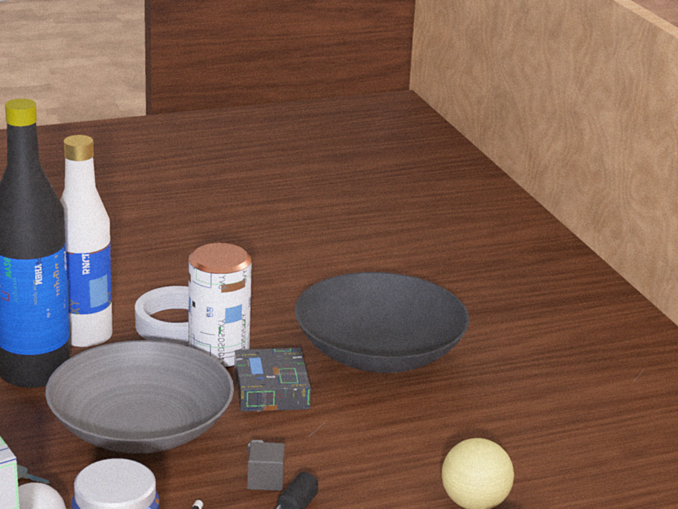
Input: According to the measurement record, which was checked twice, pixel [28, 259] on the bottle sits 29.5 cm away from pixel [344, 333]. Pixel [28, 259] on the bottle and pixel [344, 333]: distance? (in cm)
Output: 29.5 cm
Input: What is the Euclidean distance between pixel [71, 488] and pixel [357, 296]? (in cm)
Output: 34.8 cm
